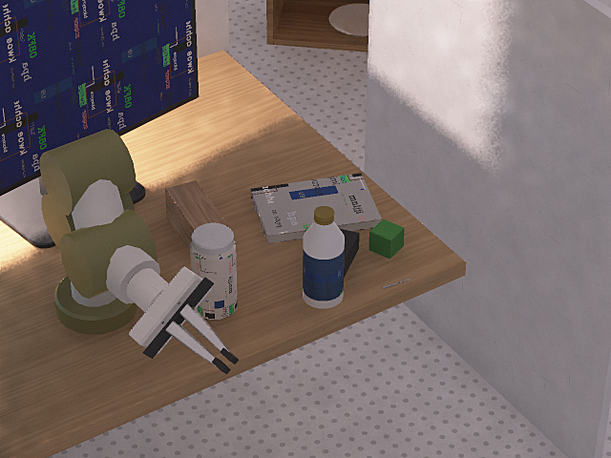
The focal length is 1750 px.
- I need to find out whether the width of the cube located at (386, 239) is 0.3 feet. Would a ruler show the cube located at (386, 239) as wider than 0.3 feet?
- No
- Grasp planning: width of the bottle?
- Something like 0.2 feet.
